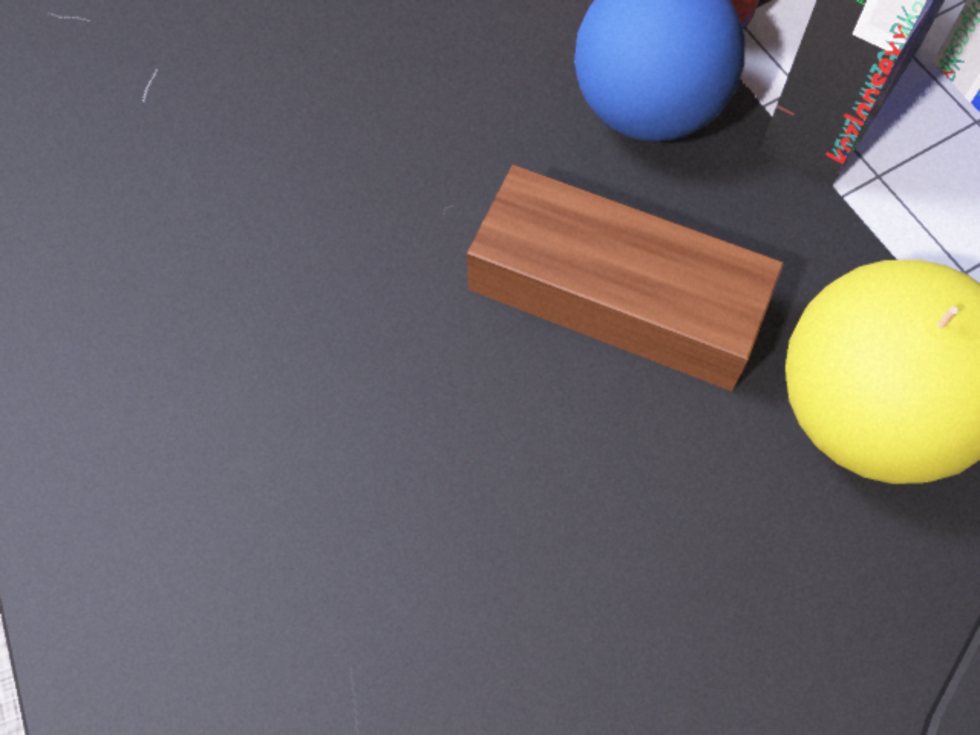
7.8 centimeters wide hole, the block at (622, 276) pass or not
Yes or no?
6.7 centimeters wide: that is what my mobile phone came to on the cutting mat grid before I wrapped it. yes
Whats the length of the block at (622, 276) I make the block at (622, 276) about 10.7 centimeters.
